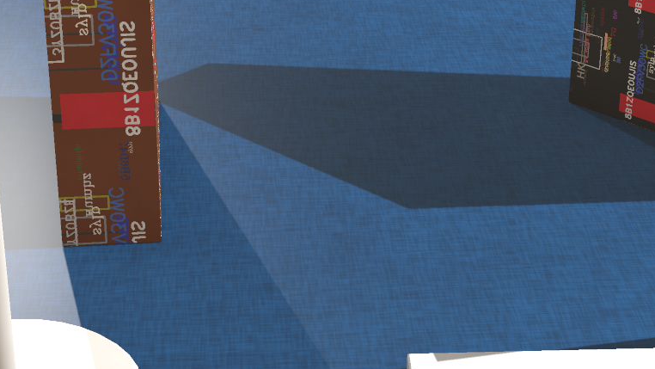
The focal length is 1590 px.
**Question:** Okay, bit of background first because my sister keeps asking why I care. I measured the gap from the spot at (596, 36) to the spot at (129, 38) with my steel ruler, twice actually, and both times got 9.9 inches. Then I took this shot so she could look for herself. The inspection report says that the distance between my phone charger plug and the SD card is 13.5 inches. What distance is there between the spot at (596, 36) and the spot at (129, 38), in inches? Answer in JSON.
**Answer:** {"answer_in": 9.9}

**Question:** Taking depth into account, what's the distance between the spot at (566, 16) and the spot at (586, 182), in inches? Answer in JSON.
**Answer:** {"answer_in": 8.1}

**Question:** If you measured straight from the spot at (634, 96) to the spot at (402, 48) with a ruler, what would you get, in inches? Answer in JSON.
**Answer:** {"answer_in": 5.7}

